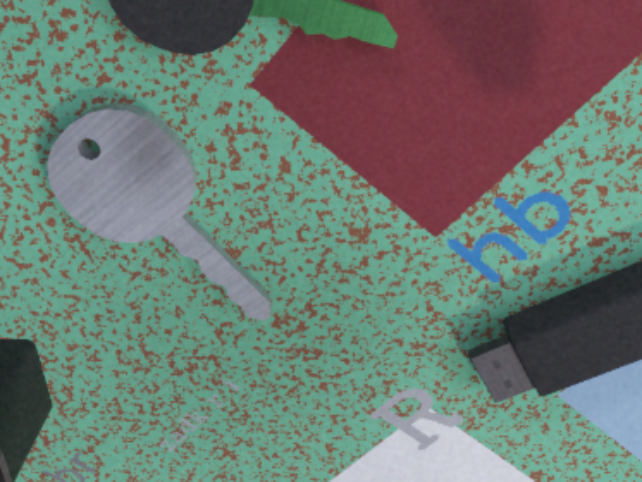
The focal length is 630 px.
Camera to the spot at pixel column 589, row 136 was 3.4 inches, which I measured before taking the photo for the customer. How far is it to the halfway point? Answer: 1.7 inches
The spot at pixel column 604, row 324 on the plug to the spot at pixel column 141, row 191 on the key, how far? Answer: 2.8 inches
